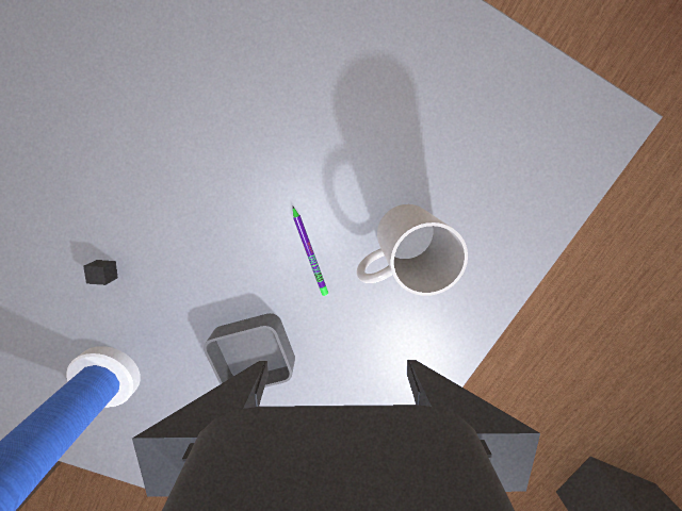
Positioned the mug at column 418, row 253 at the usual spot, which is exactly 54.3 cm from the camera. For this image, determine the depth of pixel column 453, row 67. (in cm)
46.2 cm
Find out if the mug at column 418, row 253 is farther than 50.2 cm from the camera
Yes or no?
yes
